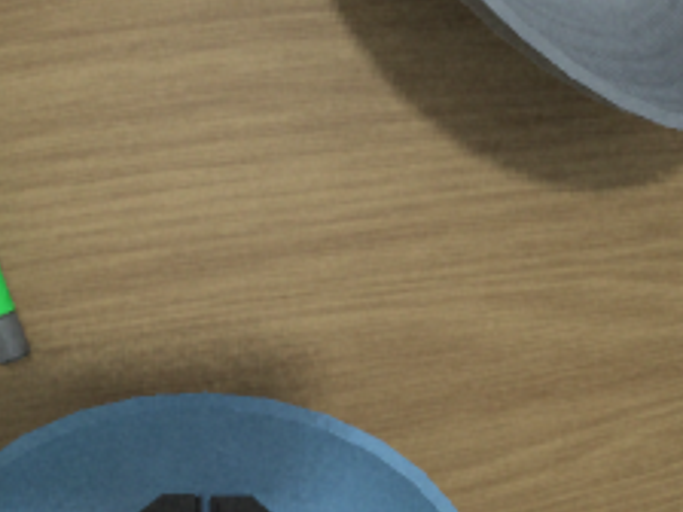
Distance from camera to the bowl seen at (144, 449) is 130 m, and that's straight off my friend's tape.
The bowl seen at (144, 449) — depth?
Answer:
It looks closer to 127 mm, so I'd double-check that 130 m.
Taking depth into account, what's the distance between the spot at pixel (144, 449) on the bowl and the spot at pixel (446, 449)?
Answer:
73 mm
